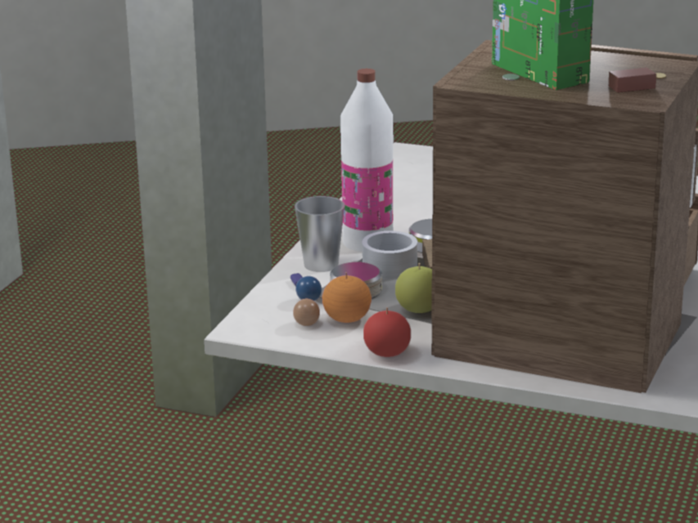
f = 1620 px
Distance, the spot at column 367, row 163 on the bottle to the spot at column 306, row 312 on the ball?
1.1 ft
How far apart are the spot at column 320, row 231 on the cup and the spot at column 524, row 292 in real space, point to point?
1.5 ft
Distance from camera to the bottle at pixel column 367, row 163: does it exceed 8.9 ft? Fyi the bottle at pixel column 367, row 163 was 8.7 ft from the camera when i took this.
no
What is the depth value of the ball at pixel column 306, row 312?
8 ft
